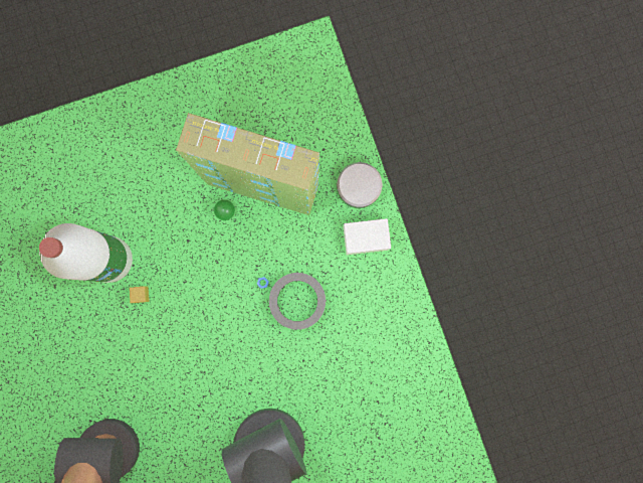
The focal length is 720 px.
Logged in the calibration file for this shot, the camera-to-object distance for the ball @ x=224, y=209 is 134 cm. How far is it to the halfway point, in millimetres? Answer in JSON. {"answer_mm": 670}
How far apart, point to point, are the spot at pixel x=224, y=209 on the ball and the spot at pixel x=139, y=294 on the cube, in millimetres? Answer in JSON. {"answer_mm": 223}
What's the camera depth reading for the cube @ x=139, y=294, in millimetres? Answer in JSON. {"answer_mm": 1336}
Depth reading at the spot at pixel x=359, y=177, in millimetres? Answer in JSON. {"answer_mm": 1352}
